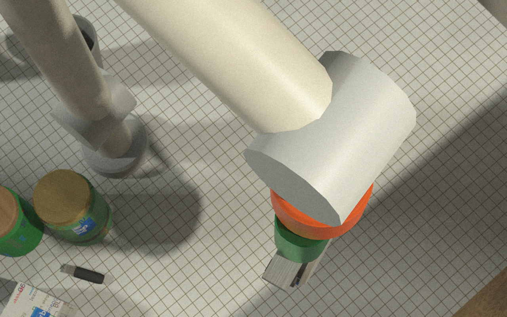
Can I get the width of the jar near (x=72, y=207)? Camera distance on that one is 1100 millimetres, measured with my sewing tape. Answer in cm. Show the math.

Distance from the camera = 110.0 cm (given)
Edge pixels: (55, 231), (90, 183)
Size in pixels = sqrt((90 - 55)^2 + (231 - 183)^2) = 59 px
Focal length: about 720 px
True size = distance from the camera * size in pixels / focal length = 110.0 * 59 / 720 = 9.0 cm
